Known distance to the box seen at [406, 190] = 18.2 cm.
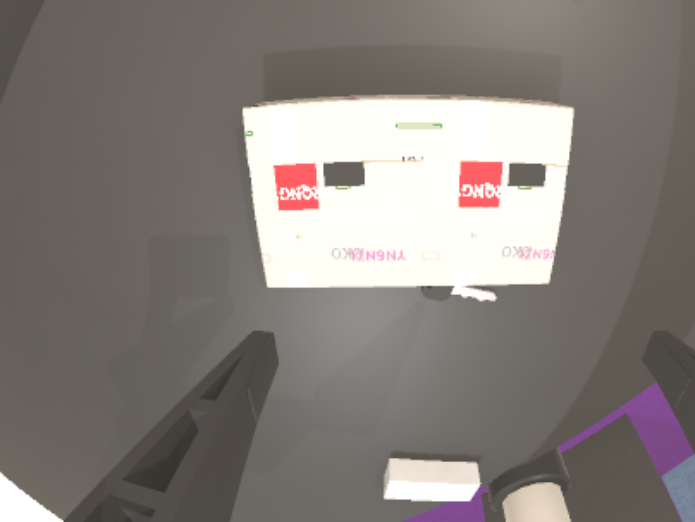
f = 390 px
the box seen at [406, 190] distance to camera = 18.2 cm
